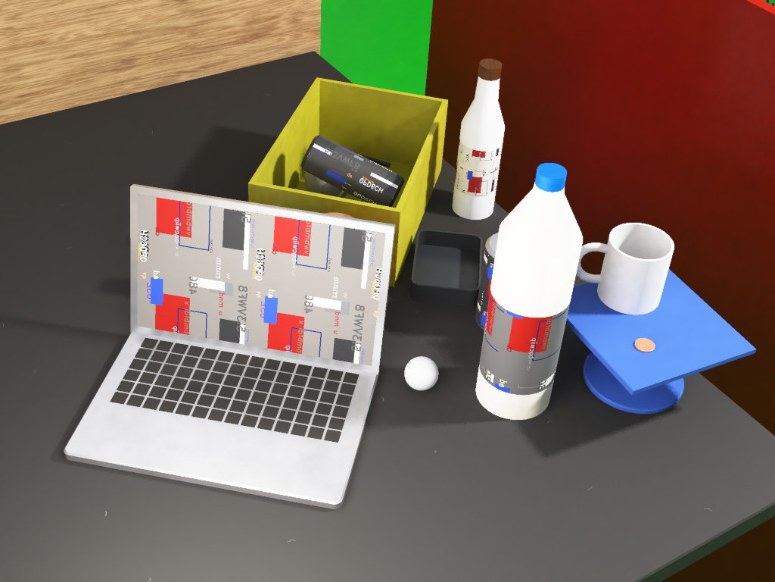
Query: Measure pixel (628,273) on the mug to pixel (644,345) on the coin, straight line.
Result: 0.08 meters
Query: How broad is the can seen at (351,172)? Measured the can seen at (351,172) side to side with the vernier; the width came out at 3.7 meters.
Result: That 3.7 meters doesn't fit this picture. I'd estimate 0.05 meters.
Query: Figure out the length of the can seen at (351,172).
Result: 0.13 meters
